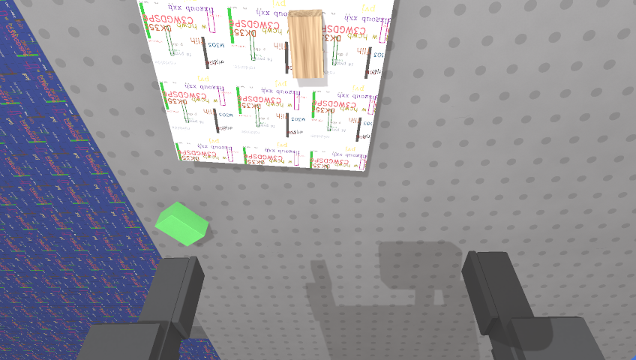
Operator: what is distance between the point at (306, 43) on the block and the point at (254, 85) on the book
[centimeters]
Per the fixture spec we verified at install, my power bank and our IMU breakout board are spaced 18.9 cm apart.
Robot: 5.3 cm
